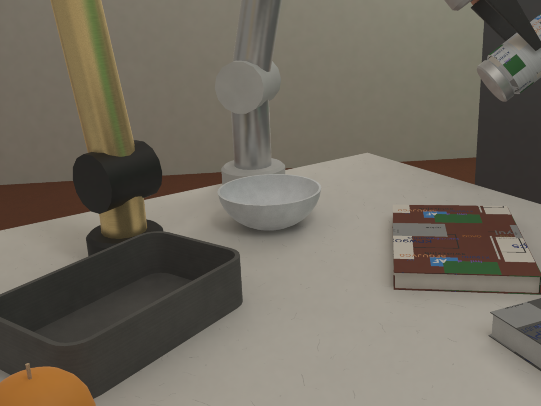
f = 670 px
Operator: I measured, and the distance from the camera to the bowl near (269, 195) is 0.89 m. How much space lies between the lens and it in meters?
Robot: 0.89 m
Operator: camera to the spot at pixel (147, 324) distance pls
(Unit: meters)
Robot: 0.535 m
